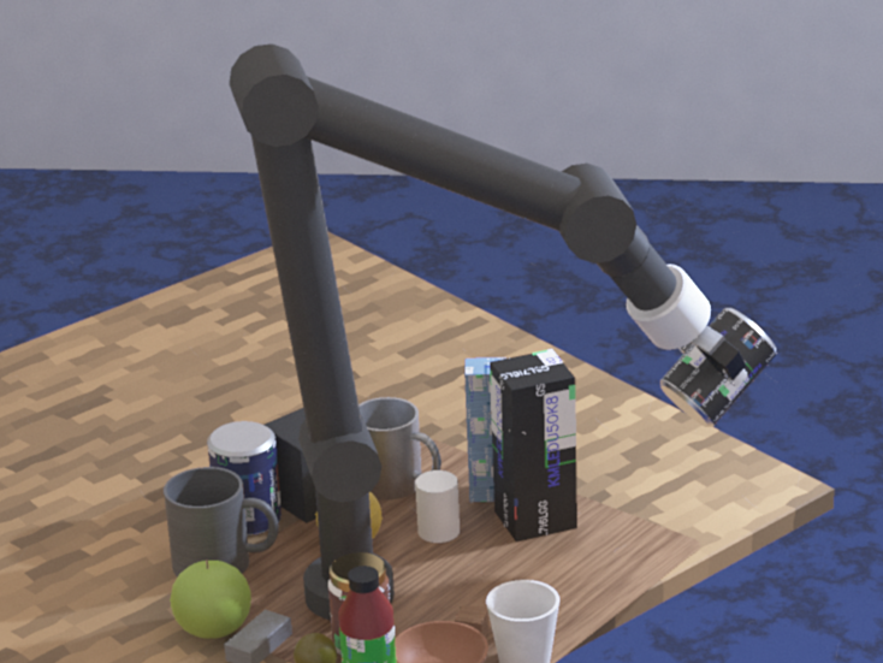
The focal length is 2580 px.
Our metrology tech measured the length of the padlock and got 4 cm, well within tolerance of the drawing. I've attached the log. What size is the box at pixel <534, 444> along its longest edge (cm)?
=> 21 cm
